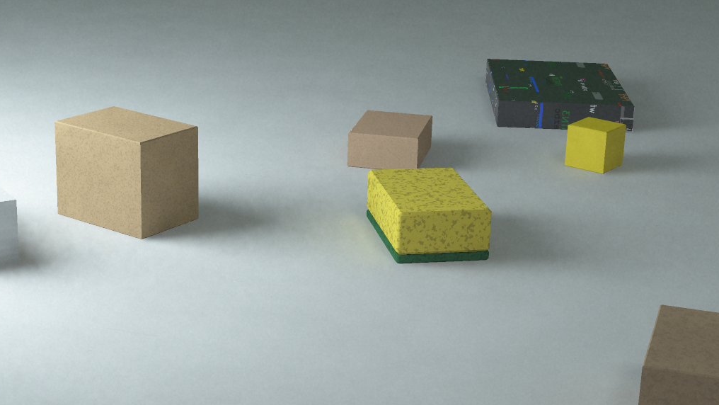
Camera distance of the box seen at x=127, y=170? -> 96.7 centimeters
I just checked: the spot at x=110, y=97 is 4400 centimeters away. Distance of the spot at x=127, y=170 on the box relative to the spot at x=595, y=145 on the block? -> 39.3 centimeters
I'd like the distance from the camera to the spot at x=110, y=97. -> About 133.5 centimeters, going by the photo. Is 4400 centimeters a typo?
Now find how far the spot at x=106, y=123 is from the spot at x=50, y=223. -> 7.9 centimeters
